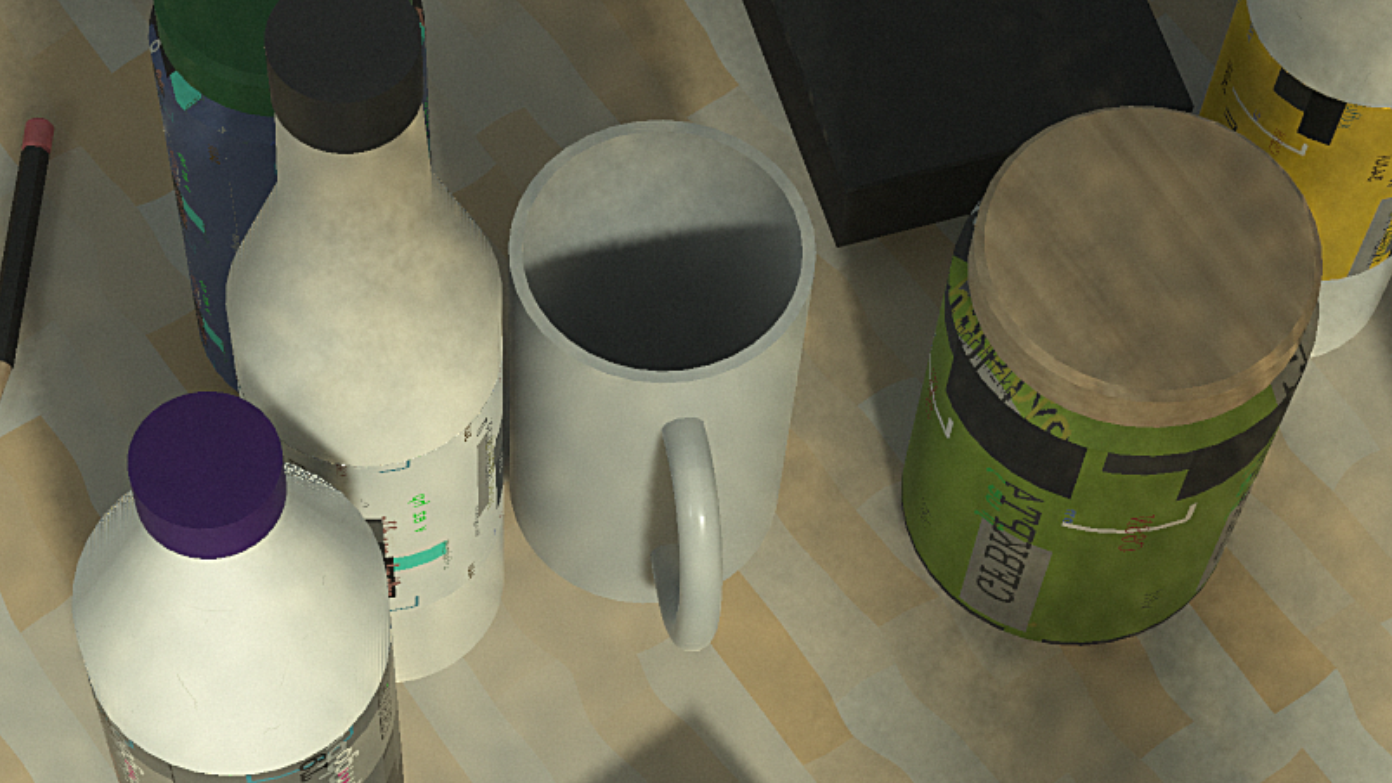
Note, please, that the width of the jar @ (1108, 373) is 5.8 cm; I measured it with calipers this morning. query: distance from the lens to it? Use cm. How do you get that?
True size = 5.8 cm (your figure)
Opposite edges: (941, 304), (1269, 445)
Apparent size = √((1269 - 941)² + (445 - 304)²) = 357 px
Focal length ≈ 3230 px
Depth = focal length × true size / apparent size = 3230 × 5.8 / 357 = 52.5 cm
